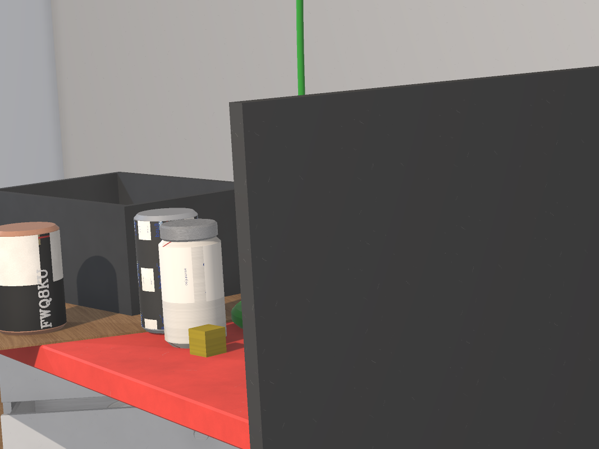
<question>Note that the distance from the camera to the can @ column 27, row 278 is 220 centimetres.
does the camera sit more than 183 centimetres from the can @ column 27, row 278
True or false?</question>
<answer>true</answer>
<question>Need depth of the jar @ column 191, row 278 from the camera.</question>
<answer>about 207 centimetres</answer>
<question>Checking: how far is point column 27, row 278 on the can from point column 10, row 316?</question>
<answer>about 6 centimetres</answer>
